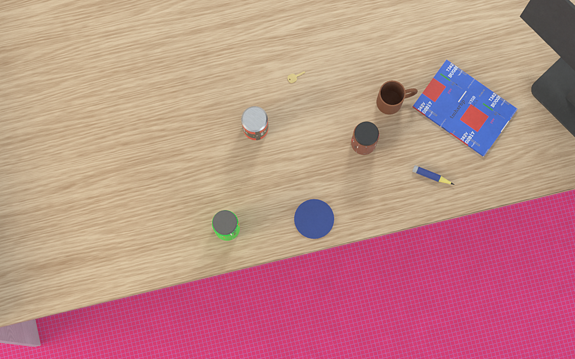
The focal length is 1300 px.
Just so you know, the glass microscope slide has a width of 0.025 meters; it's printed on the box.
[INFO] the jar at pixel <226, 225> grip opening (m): 0.06
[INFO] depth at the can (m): 3.23
